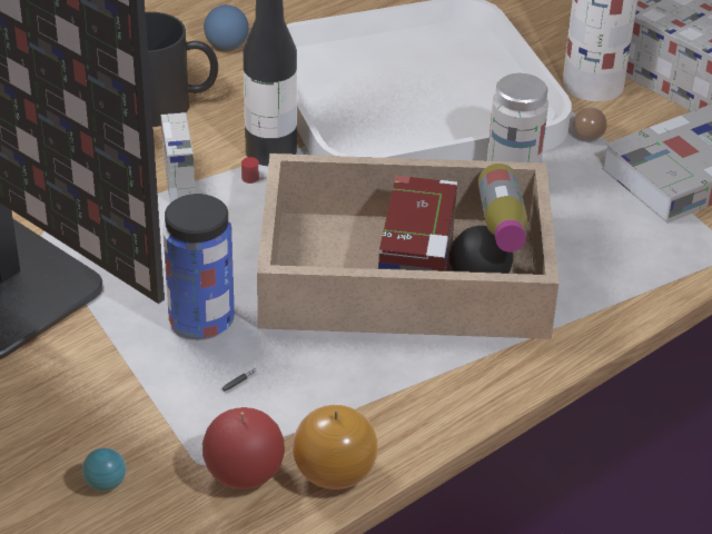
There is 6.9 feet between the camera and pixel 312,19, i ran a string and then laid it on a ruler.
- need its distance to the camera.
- 6.9 feet.
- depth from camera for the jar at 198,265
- Approximately 5.1 feet.
